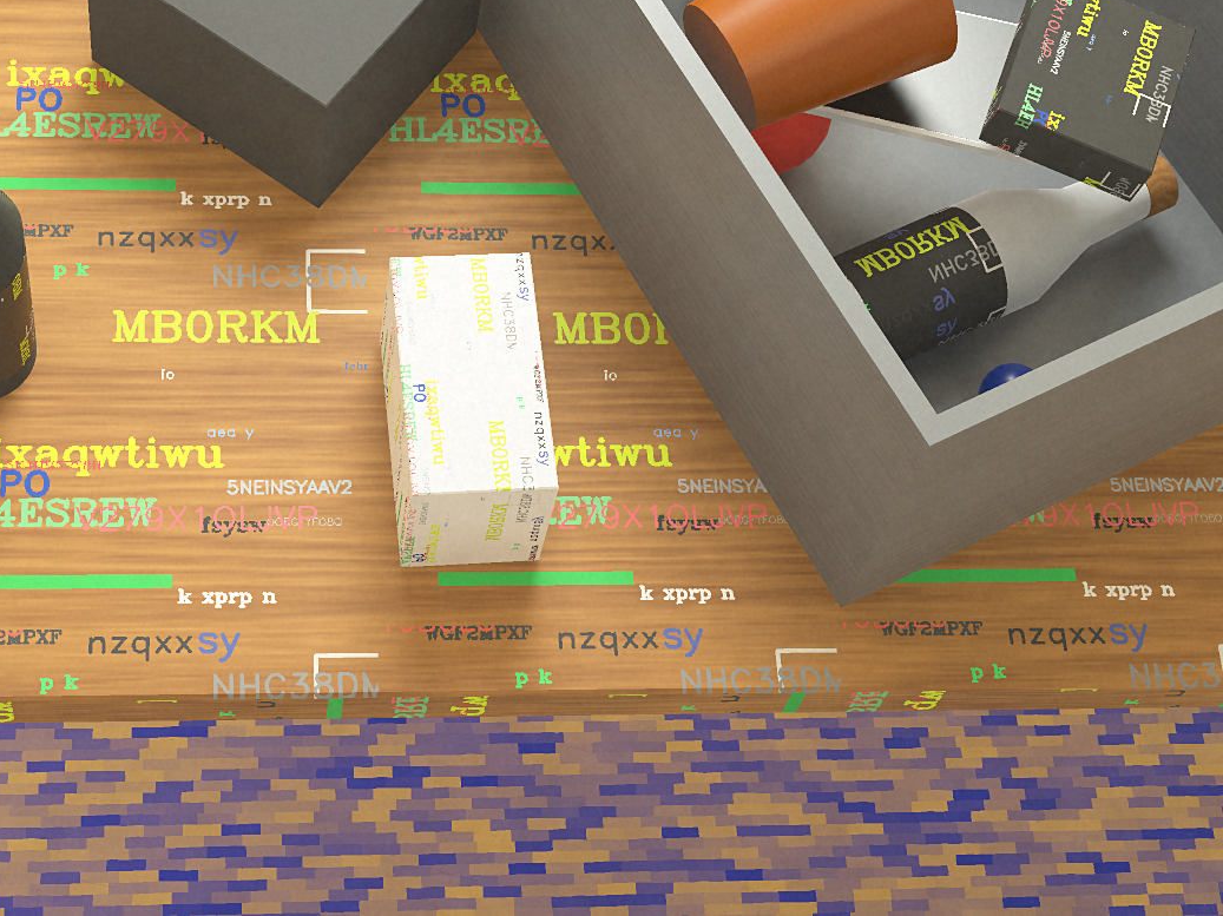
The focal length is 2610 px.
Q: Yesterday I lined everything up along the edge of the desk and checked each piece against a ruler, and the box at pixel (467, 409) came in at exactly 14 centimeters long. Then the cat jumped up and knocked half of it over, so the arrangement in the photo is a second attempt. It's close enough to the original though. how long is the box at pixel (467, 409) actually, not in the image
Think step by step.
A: Physical size ≈ 14.0 cm, as given
Answer: 14.0 cm
